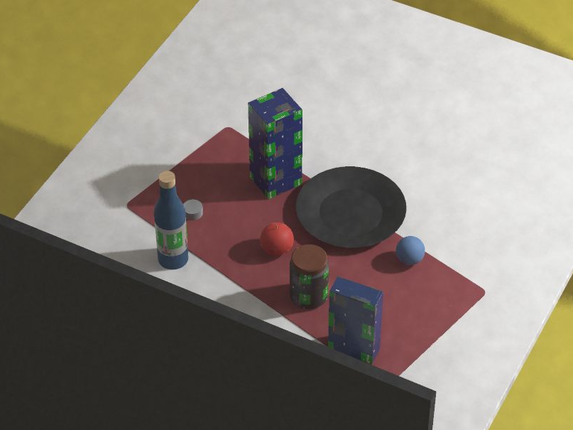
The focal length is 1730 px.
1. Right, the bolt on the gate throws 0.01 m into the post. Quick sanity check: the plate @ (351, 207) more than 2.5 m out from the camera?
Yes
